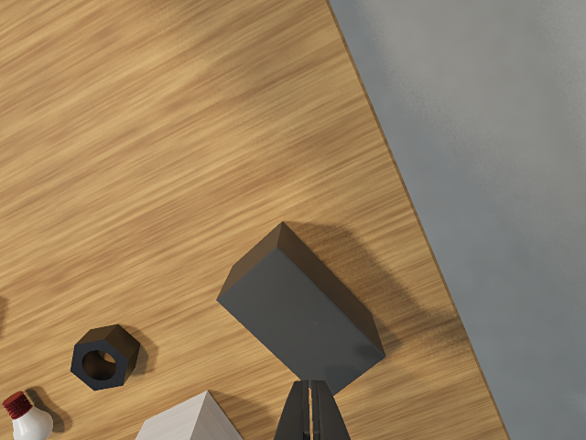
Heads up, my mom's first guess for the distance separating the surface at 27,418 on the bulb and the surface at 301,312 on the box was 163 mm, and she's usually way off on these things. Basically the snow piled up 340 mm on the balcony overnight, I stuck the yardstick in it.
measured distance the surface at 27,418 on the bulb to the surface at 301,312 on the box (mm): 196
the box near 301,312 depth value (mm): 180
